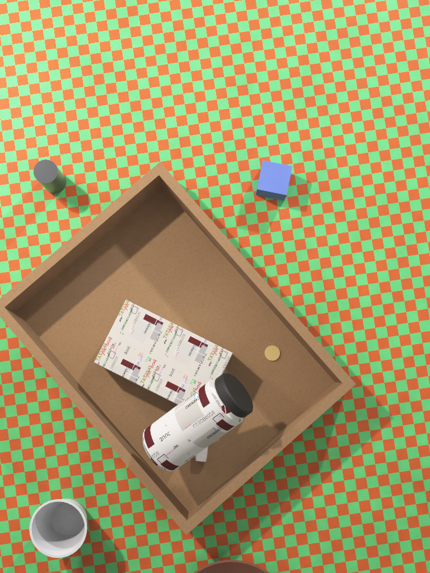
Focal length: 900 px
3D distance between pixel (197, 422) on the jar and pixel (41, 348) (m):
0.245
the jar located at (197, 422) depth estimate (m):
1.13
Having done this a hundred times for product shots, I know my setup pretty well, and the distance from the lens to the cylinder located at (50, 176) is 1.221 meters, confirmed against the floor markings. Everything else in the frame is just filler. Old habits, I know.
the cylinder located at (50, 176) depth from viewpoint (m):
1.221
